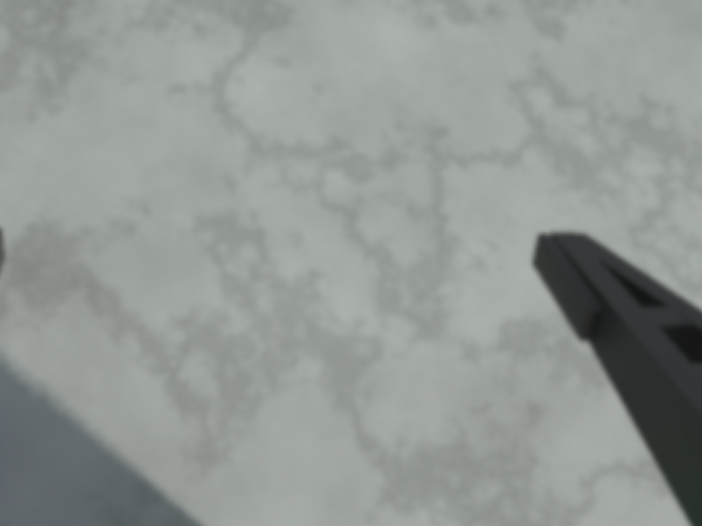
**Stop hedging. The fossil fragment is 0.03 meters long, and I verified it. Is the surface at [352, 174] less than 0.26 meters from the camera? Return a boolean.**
false

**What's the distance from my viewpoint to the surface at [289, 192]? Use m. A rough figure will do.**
about 0.34 meters

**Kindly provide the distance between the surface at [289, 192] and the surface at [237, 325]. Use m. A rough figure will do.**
about 0.06 meters

